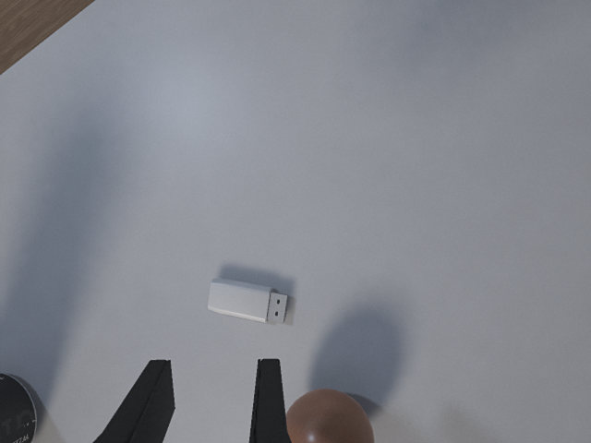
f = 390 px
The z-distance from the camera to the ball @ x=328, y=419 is 6.4 in.
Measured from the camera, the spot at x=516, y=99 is 7.1 in away.
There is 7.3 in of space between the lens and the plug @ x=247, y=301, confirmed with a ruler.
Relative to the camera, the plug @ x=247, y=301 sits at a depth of 7.3 in.
